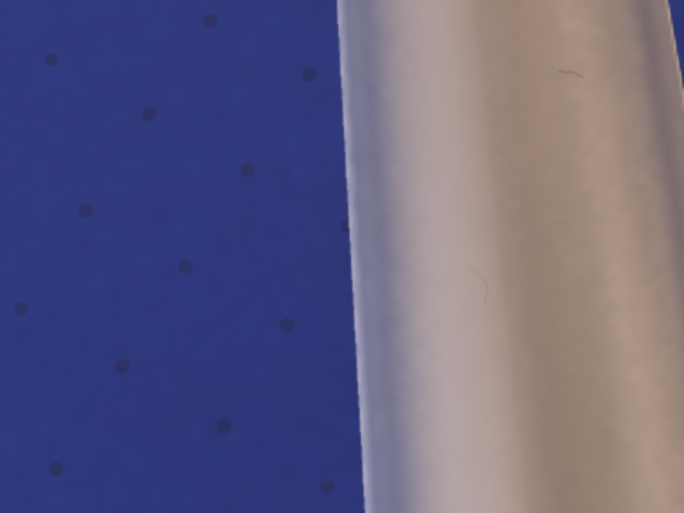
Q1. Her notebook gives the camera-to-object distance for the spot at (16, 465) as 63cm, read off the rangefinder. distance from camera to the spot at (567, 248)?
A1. 20.9cm

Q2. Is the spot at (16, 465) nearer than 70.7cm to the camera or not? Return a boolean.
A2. true

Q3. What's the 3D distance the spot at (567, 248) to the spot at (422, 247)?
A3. 1.4cm

